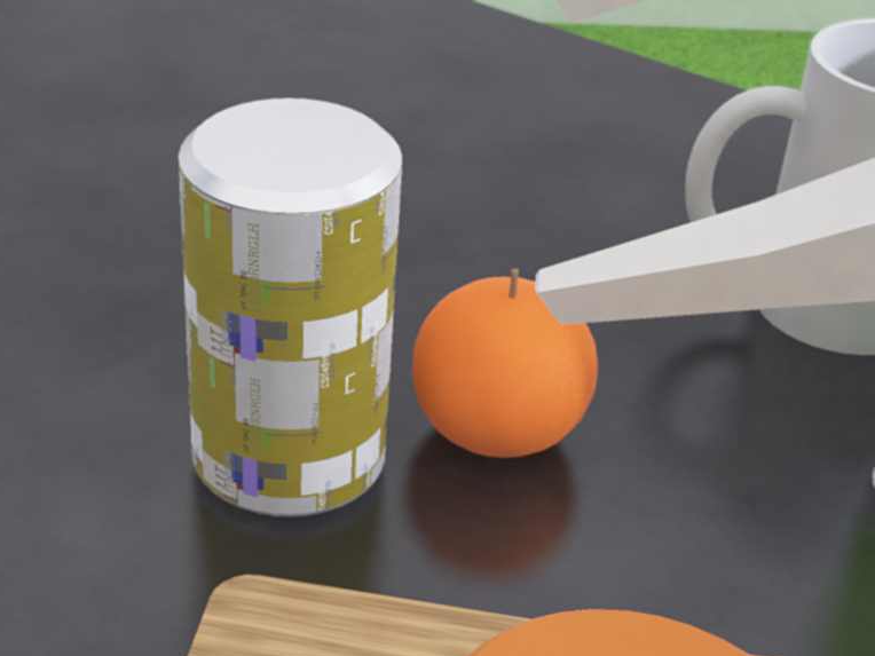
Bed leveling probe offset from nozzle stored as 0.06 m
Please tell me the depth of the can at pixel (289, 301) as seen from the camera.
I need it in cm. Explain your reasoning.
True size ≈ 13.3 cm
Opposite edges: (290, 99), (290, 516)
Apparent size = 516 - 99 = 417 px
Focal length ≈ 1500 px
Depth = focal length * true size / apparent size = 1500 * 13.3 / 417 = 47.8 cm
